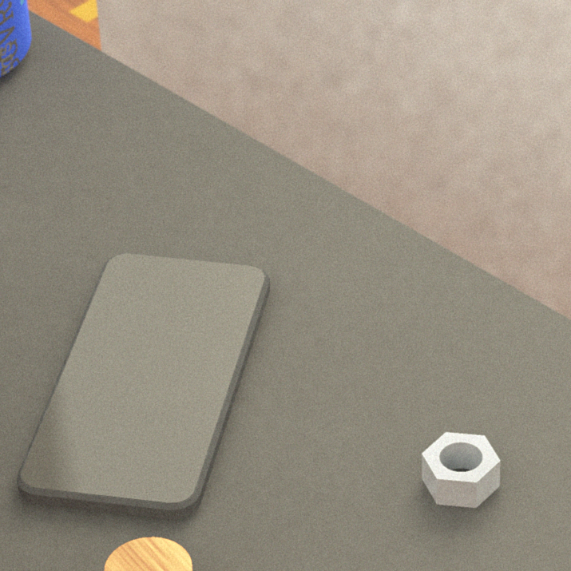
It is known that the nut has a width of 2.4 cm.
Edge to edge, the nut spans 2.4 cm.
